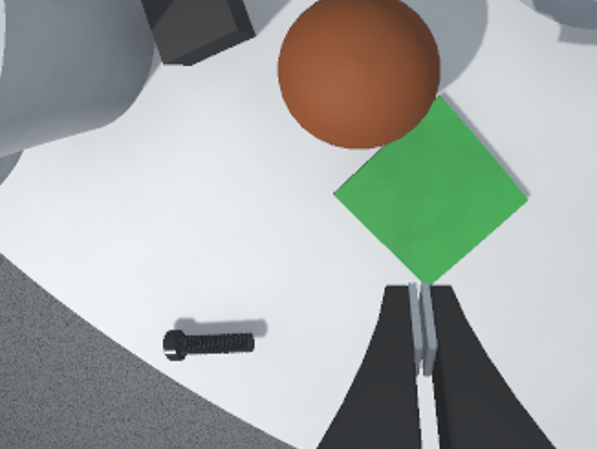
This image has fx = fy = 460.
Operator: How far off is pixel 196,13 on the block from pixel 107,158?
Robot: 87 mm
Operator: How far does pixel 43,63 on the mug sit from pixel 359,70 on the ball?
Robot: 94 mm
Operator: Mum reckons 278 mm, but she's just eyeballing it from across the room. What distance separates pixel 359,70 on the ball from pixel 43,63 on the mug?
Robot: 94 mm
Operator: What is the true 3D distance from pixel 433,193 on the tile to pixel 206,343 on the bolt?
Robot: 128 mm
